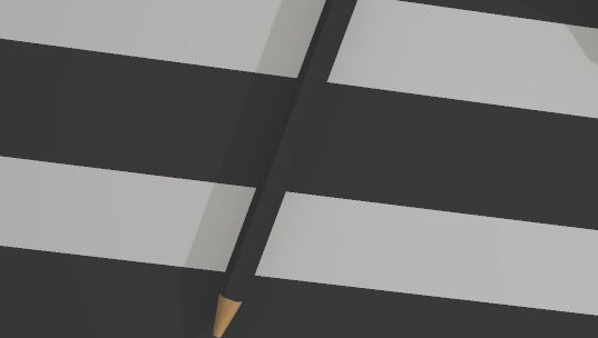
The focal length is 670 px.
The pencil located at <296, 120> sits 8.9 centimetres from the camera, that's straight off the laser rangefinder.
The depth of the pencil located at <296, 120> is 8.9 centimetres.
